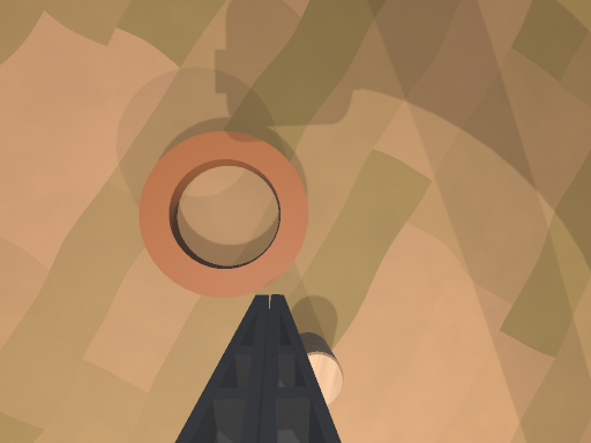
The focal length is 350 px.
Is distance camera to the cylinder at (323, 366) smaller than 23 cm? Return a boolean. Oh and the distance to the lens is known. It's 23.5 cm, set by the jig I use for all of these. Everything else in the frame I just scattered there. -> false
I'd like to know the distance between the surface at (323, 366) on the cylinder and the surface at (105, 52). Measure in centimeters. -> 29 cm
